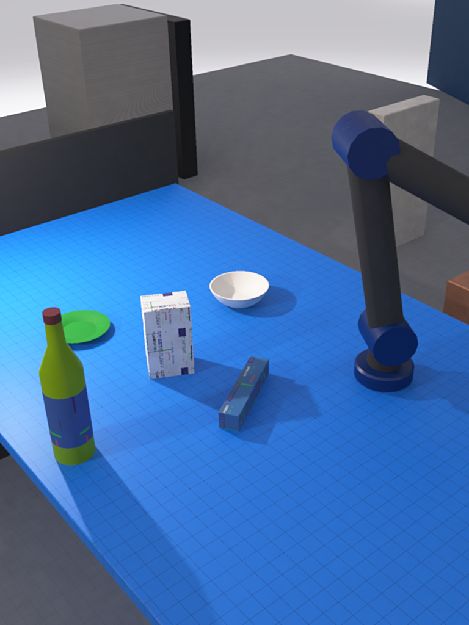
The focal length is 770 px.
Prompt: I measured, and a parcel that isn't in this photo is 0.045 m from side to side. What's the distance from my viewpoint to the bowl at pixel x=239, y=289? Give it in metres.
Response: ~1.91 m

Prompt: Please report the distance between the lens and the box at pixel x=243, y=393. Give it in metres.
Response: ~1.5 m

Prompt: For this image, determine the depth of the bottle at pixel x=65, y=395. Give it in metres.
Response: ~1.31 m

